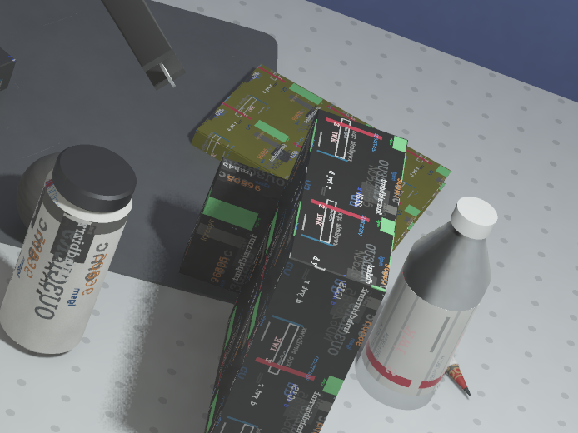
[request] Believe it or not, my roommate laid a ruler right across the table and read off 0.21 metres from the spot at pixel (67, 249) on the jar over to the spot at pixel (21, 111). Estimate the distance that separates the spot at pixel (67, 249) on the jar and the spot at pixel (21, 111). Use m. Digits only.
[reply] 0.21
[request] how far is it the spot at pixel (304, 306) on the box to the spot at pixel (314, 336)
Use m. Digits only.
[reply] 0.02
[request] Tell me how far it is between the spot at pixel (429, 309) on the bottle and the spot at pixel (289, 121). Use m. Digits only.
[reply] 0.22
